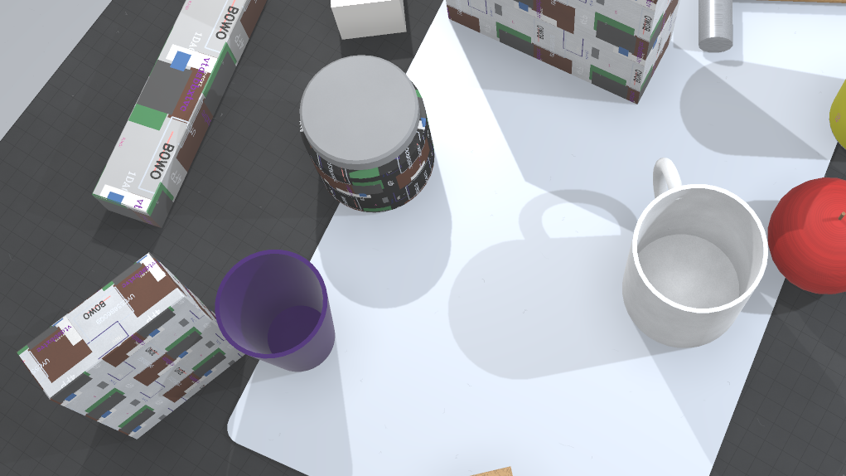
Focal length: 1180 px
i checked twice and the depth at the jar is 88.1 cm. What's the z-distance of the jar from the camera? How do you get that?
Distance ≈ 88.1 cm, as given
No estimate is needed, so the answer is 88.1 cm.
